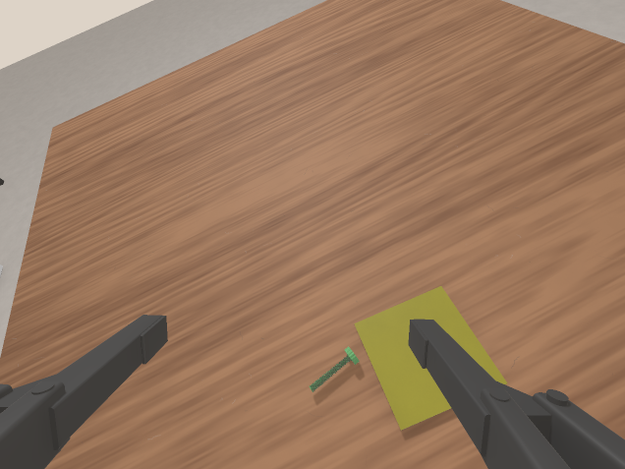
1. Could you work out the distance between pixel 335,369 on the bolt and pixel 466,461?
about 10.5 cm
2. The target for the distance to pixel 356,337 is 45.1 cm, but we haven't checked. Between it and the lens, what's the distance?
about 26.8 cm
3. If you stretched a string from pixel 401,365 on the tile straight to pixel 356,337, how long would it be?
about 4.3 cm
